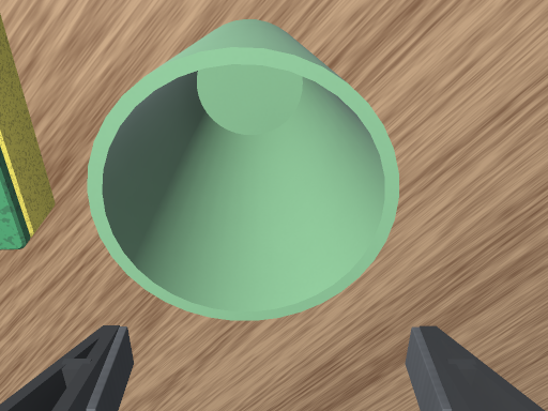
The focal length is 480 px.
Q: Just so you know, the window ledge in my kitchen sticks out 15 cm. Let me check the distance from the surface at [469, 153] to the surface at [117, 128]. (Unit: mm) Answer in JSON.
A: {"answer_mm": 157}
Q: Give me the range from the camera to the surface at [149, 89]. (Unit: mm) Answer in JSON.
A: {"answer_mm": 89}
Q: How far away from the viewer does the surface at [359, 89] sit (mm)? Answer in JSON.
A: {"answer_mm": 186}
